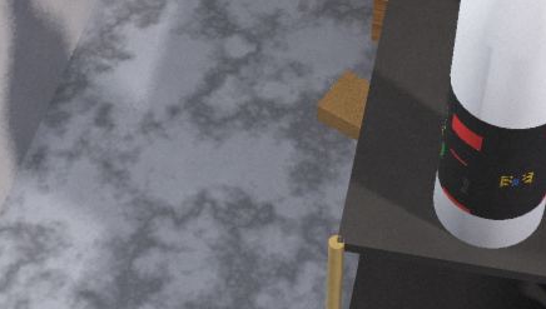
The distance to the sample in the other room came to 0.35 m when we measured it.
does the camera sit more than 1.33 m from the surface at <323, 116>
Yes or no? Yes
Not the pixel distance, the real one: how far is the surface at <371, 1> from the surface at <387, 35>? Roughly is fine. 0.45 m
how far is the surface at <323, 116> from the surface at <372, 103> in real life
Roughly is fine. 0.37 m
